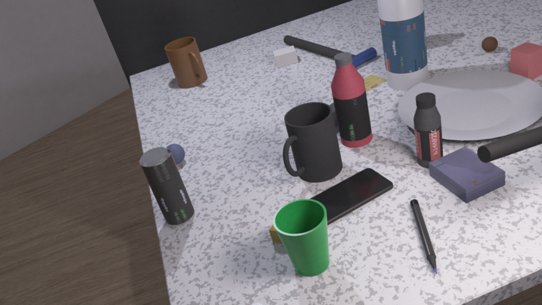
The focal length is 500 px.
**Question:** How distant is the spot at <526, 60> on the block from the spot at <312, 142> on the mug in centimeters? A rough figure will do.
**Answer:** About 47 cm

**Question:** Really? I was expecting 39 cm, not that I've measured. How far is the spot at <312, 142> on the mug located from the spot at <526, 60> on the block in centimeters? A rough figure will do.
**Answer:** About 47 cm

